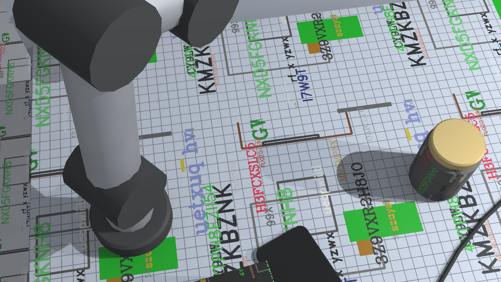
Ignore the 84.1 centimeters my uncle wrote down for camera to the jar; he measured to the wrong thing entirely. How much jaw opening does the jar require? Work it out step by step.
Depth ≈ 75.8 cm
Edge pixels: (423, 141), (469, 177)
Span in pixels = √((469 − 423)² + (177 − 141)²) = 58 px
Focal length ≈ 600 px
Physical span = depth × span in pixels / focal length = 75.8 × 58 / 600 = 7.3 cm
